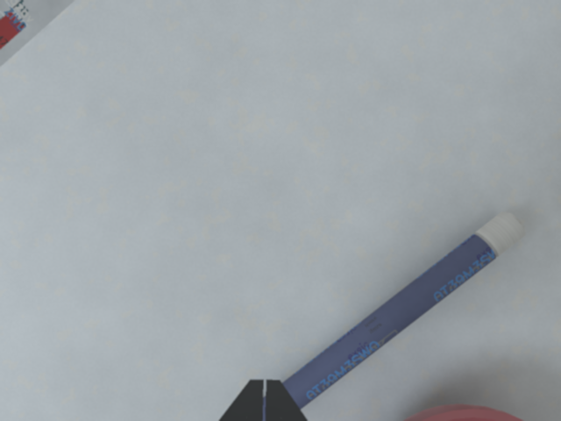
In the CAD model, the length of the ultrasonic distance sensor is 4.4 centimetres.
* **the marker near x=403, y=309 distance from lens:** 15.9 centimetres.
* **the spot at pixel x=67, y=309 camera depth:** 16.7 centimetres.
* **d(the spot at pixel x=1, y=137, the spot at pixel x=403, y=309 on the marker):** 15.9 centimetres.
